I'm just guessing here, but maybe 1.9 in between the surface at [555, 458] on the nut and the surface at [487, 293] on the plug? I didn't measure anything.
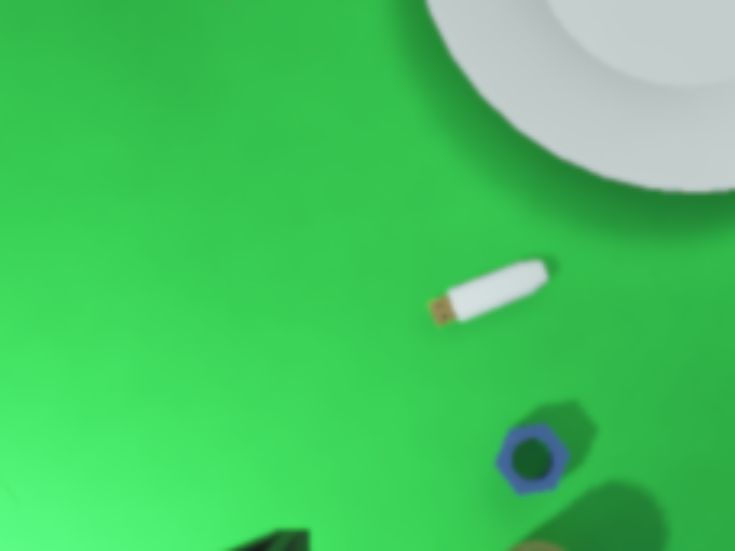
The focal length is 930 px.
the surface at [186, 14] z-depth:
12.1 in
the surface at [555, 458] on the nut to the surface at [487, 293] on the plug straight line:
2.1 in
